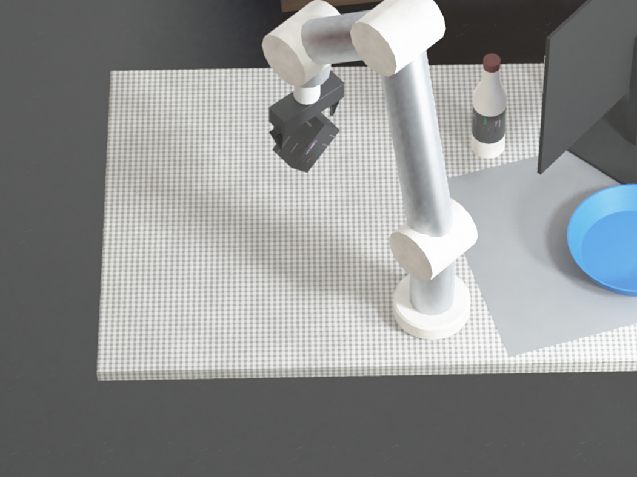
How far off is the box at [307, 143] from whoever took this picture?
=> I'd estimate 488 centimeters.
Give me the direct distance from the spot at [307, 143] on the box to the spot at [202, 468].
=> ~105 centimeters
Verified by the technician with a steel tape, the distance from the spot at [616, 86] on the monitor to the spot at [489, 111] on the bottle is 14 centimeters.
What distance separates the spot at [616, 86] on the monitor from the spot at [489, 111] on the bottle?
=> 14 centimeters
